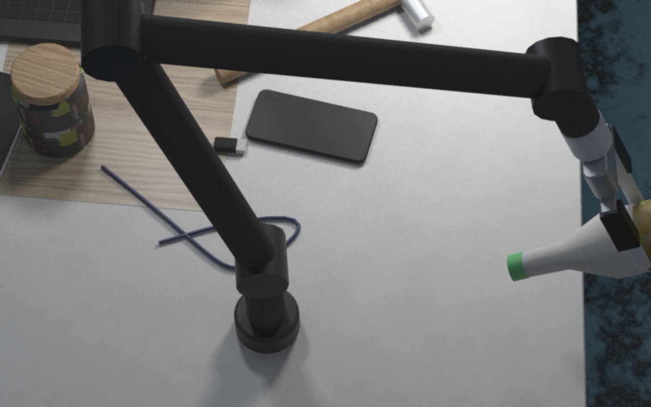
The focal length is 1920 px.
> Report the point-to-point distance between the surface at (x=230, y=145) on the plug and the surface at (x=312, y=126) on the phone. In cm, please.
10 cm
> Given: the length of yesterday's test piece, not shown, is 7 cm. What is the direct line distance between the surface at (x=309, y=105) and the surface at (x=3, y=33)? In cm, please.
40 cm
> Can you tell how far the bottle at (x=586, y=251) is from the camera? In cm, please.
208 cm
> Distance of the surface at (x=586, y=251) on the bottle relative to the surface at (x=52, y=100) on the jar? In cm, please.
64 cm
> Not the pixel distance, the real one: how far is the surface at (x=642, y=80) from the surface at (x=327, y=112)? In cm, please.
120 cm
